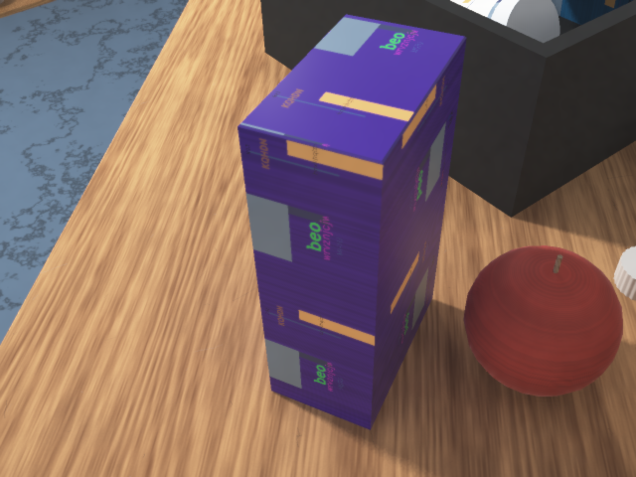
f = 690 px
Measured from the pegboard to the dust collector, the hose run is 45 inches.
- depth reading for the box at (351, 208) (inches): 10
